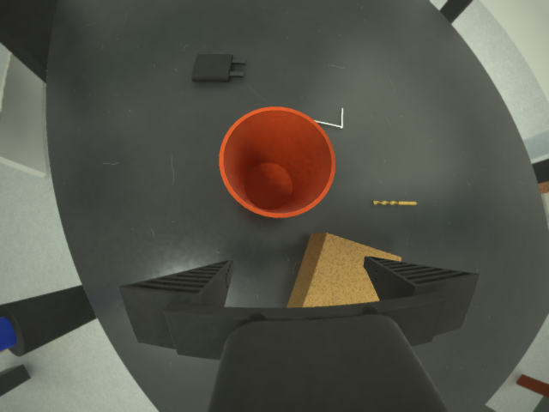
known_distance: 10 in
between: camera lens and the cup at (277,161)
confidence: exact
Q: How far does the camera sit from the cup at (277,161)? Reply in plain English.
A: The cup at (277,161) is at a depth of 10 in.
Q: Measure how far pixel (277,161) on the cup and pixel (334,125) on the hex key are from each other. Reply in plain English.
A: The 3D distance between pixel (277,161) on the cup and pixel (334,125) on the hex key comes to 3.5 in.
